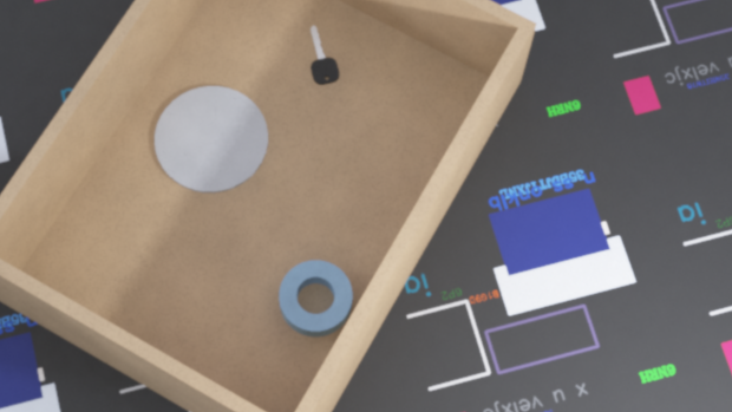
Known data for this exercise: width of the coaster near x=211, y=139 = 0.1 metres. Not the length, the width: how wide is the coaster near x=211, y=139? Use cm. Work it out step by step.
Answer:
Physical span ≈ 10.0 cm, as given
So the width is 10.0 cm.
